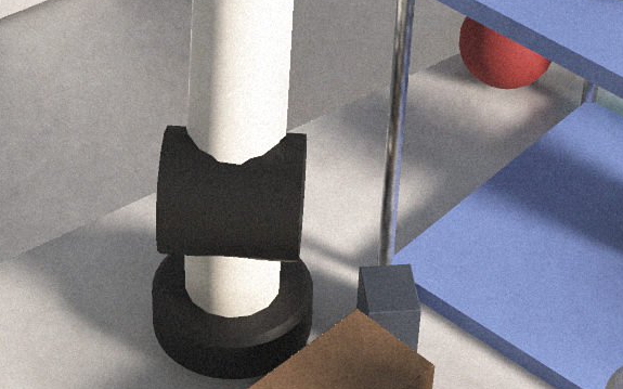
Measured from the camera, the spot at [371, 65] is 245.7 centimeters away.
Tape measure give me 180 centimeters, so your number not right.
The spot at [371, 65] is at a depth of 180 centimeters.
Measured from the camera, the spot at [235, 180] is 72.7 centimeters away.
